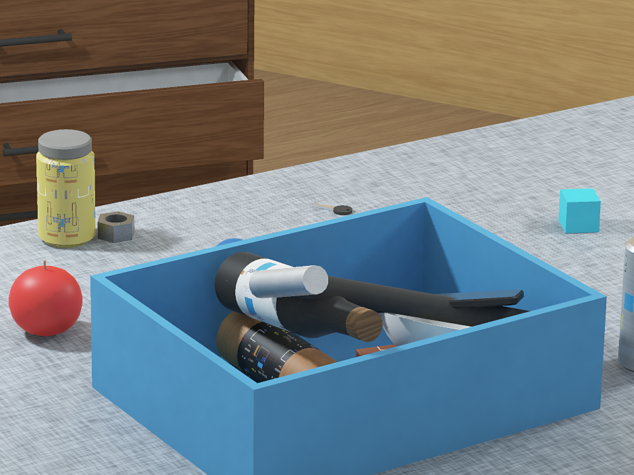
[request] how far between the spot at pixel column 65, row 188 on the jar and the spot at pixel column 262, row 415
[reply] approx. 0.63 m
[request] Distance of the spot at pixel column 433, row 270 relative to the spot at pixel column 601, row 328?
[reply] approx. 0.27 m
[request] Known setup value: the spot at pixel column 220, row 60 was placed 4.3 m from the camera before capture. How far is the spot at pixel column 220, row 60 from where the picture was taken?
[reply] 4.3 m
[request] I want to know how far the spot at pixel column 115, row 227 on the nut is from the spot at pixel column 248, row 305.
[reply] approx. 0.4 m
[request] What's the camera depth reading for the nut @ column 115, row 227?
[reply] approx. 3.02 m
